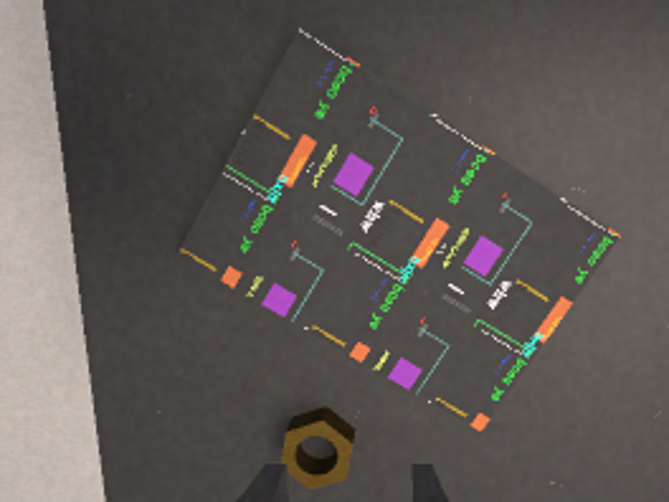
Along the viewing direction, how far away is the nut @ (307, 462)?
Roughly 394 mm
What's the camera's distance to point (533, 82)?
Roughly 352 mm
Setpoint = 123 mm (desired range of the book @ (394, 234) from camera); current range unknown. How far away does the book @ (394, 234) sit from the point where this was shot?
Roughly 364 mm
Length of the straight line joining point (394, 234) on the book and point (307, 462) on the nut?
Roughly 145 mm
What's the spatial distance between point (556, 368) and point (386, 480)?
Roughly 123 mm
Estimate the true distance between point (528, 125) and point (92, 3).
Roughly 229 mm
